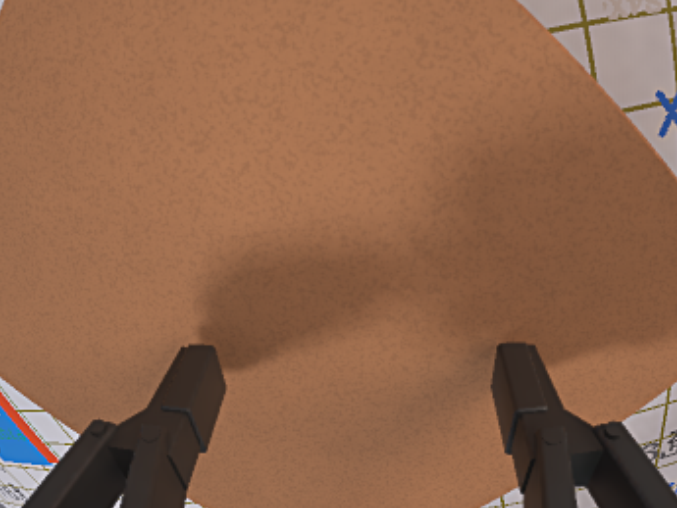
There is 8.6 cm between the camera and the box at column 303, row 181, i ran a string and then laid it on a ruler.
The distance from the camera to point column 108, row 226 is 9.6 cm.
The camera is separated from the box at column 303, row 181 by 8.6 cm.
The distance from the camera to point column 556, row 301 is 9.3 cm.
